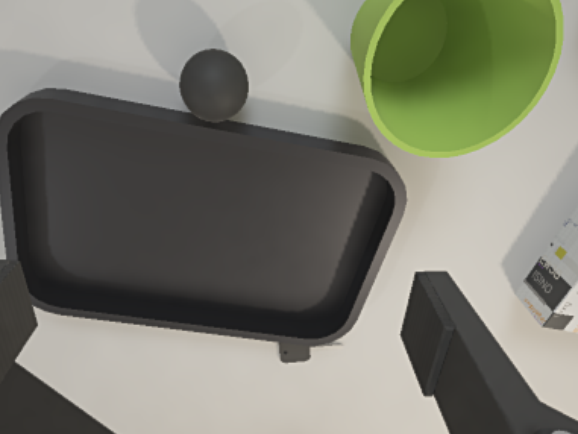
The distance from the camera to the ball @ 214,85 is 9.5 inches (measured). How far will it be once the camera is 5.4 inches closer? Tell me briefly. Going by the figure you gave, it's 4.1 inches.
